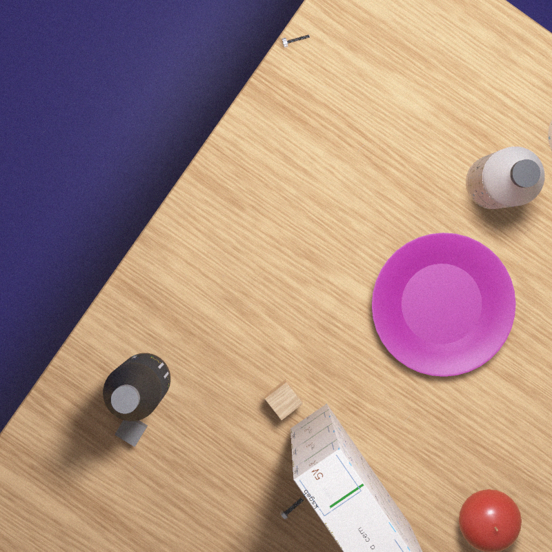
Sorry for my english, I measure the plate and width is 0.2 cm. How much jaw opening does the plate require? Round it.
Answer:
0.2 cm can't be right. It looks like about 0.2 meters.
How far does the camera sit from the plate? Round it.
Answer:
1.4 meters
